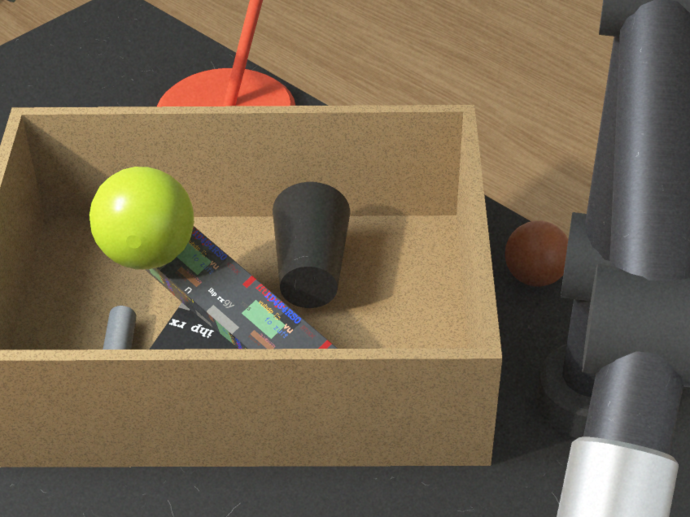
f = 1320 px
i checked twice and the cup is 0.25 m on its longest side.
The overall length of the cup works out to 0.25 m.
